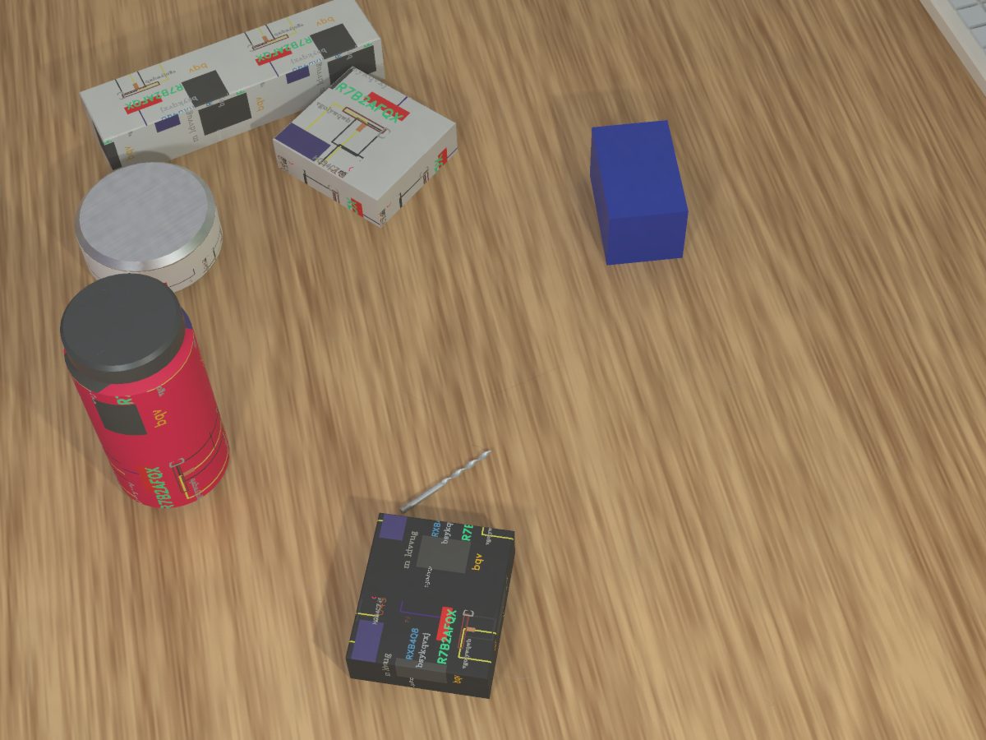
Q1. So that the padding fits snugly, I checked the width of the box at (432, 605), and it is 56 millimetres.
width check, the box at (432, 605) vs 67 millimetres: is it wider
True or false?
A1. false

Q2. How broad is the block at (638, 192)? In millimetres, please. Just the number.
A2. 41

